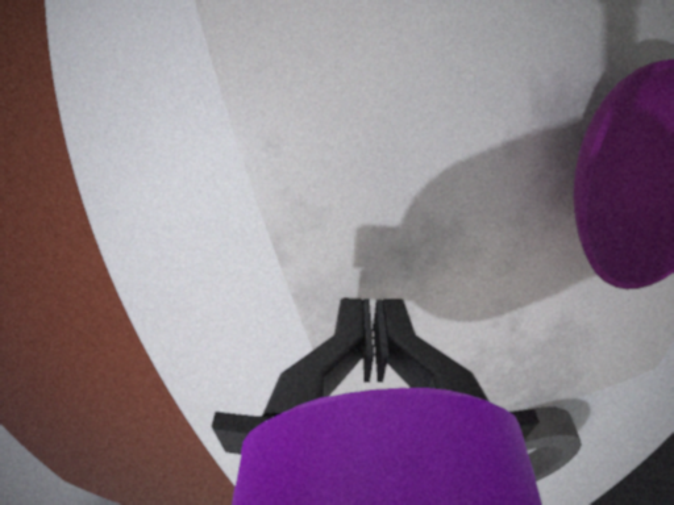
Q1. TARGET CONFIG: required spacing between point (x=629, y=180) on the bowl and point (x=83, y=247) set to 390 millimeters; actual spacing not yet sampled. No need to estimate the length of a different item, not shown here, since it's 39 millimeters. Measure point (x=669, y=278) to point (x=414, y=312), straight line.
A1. Around 156 millimeters

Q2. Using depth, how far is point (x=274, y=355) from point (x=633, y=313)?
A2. Around 204 millimeters

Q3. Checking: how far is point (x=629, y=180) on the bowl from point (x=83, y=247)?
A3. Around 1362 millimeters

